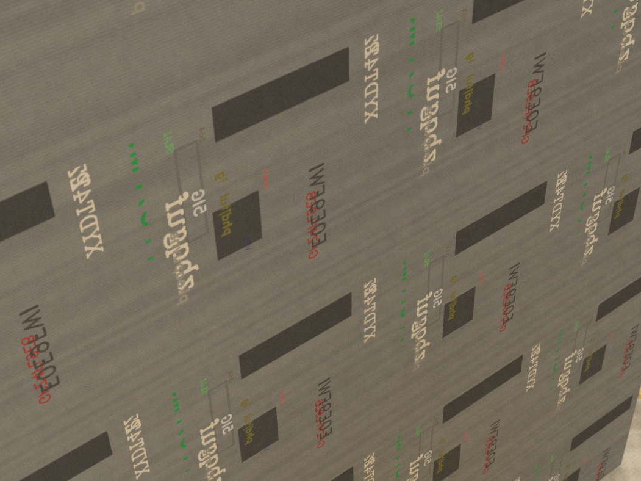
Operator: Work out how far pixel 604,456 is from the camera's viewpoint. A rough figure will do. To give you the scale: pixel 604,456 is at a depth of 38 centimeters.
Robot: 38 centimeters.
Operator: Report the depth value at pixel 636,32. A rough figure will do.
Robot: 25 centimeters.
